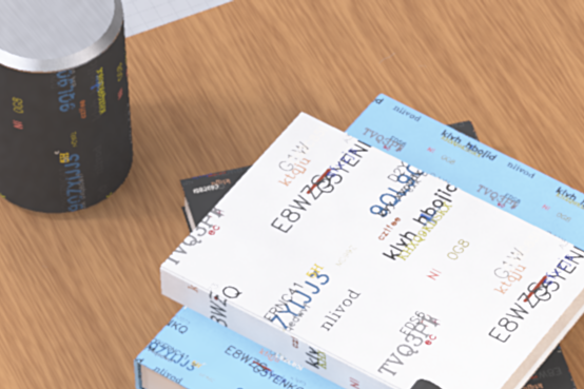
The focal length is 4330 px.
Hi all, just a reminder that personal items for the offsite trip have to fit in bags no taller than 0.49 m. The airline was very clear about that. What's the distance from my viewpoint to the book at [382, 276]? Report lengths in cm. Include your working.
Actual size: about 17.3 cm
Edges: (225, 196), (544, 360)
Size in the image = sqrt((544 - 225)^2 + (360 - 196)^2) = 359 px
Distance = focal length * actual size / size in the image = 4330 * 17.3 / 359 = 208.7 cm
